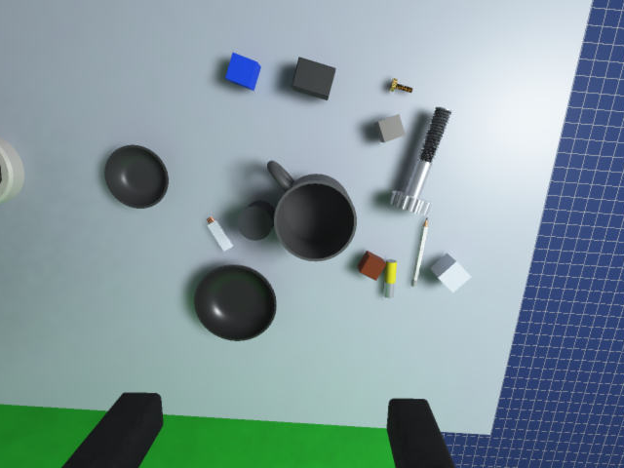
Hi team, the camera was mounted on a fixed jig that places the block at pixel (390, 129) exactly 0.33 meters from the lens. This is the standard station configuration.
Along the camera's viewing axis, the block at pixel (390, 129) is 0.33 meters out.
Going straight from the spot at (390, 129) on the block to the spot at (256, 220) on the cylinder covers 0.15 meters.
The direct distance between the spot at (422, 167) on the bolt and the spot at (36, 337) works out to 0.46 meters.
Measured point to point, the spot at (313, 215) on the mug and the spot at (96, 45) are 0.26 meters apart.
